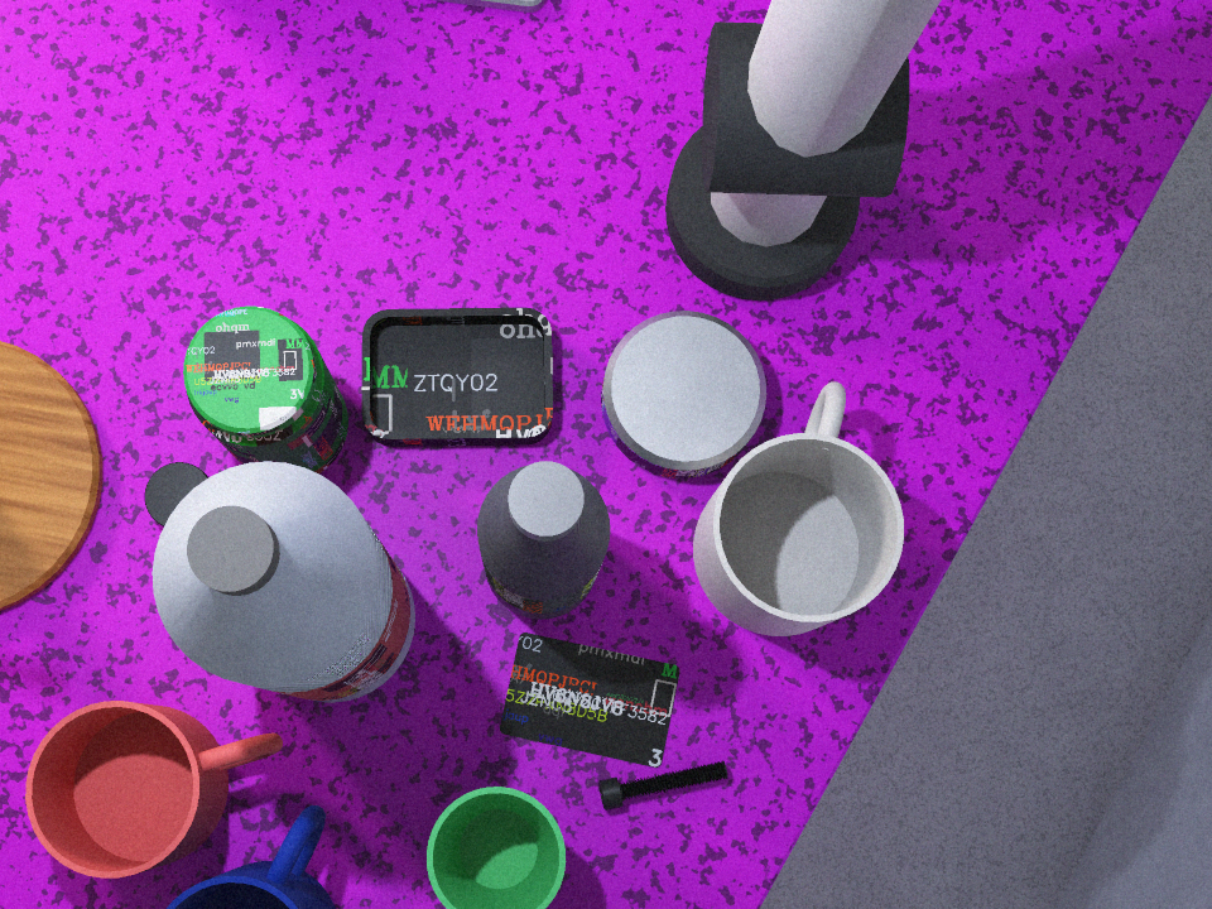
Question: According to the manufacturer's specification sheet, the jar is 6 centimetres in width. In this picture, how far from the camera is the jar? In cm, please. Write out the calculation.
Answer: True size ≈ 6.0 cm (as stated)
Endpoints: (219, 441), (315, 346)
Size in pixels = √((315 - 219)² + (441 - 346)²) = 135 px
Focal length ≈ 1690 px
Depth = focal length · true size / size in pixels = 1690 · 6.0 / 135 = 75.1 cm
